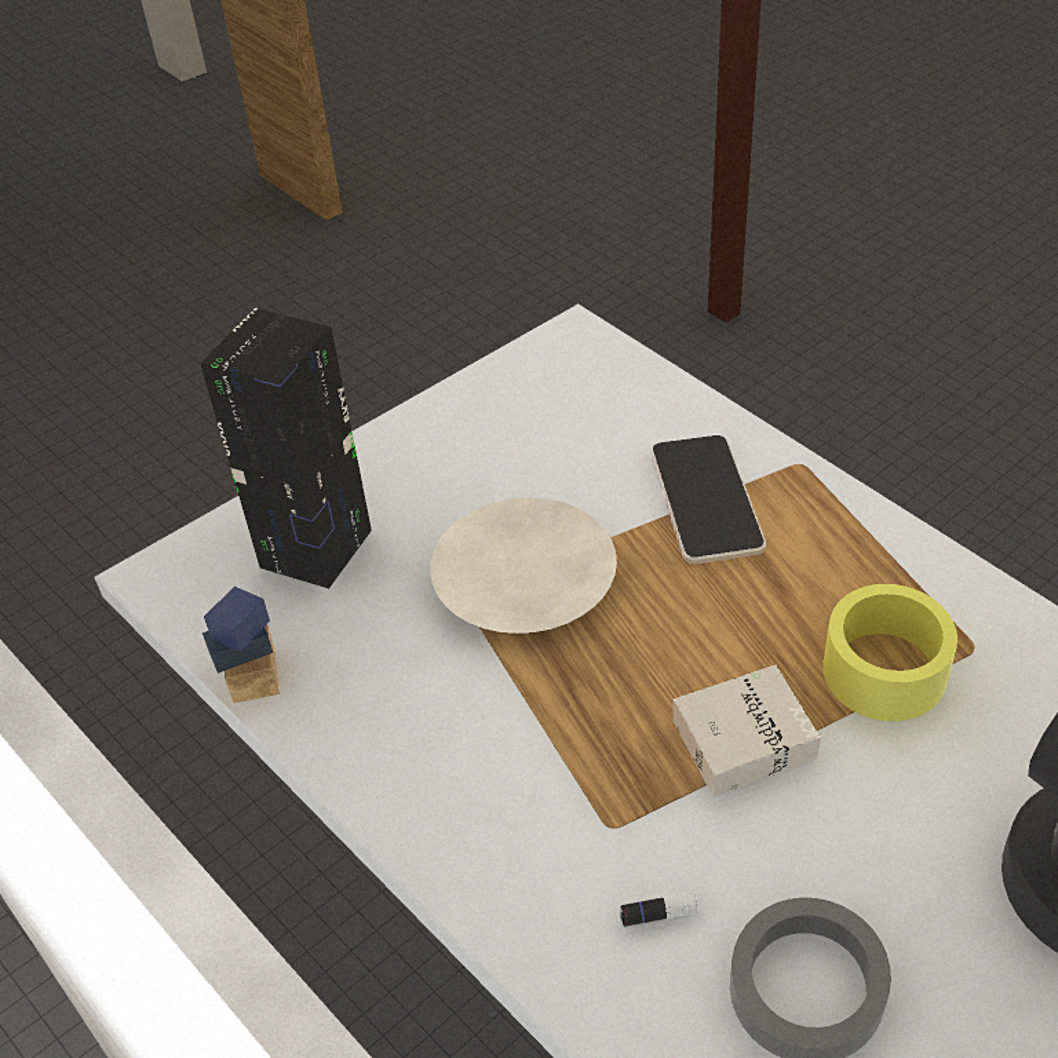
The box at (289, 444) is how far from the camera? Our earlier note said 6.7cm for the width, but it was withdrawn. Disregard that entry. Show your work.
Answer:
True size ≈ 9.4 cm
Edge pixels: (229, 460), (352, 435)
Size in pixels = sqrt((352 - 229)^2 + (460 - 435)^2) = 126 px
Focal length ≈ 1360 px
Depth = focal length * true size / size in pixels = 1360 * 9.4 / 126 = 101.5 cm
